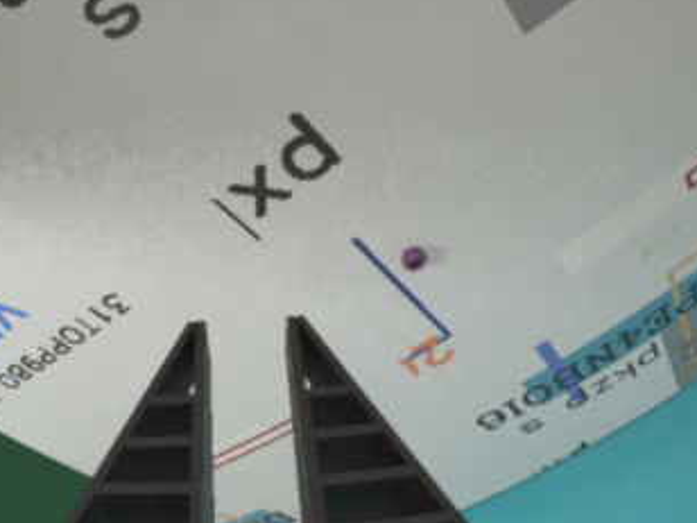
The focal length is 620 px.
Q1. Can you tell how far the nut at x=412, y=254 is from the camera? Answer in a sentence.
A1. I'd estimate 0.258 m.

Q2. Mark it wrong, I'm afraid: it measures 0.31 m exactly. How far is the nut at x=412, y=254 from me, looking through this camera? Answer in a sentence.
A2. The depth is 0.31 m.

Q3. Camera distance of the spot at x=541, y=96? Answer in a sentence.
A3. The camera is 0.268 m from the spot at x=541, y=96.

